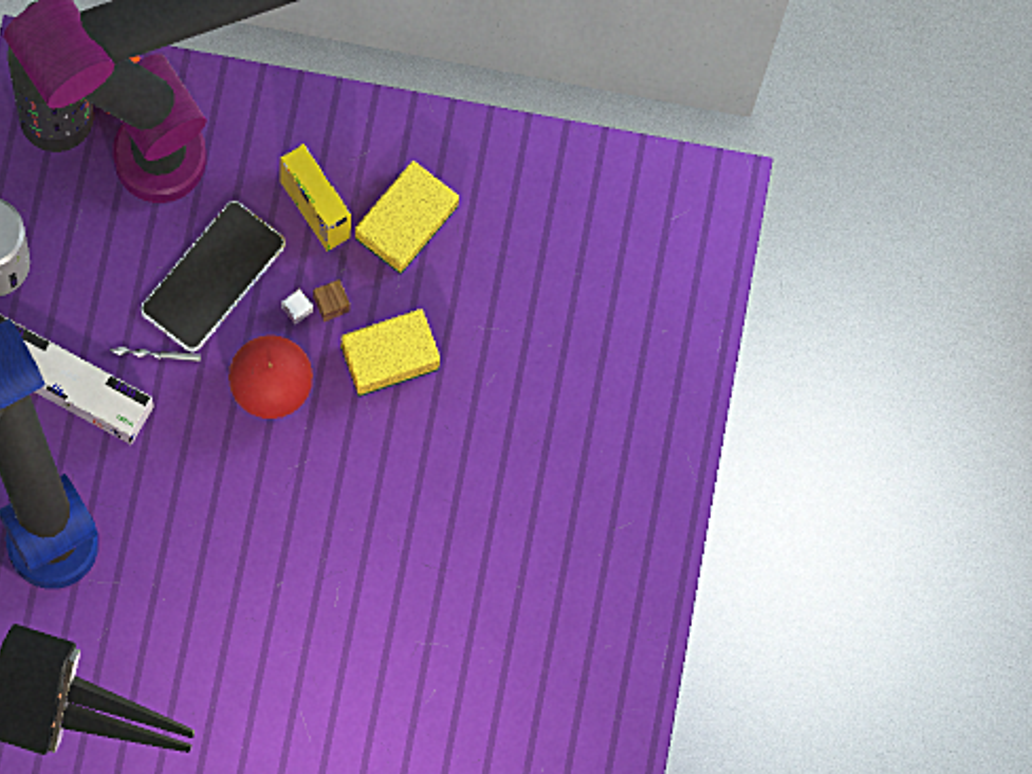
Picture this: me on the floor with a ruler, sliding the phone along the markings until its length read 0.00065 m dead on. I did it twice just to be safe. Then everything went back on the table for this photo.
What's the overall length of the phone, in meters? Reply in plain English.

Roughly 0.15 m. The 0.00065 m figure must have the wrong number or unit.

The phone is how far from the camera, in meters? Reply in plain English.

Roughly 4.32 m.

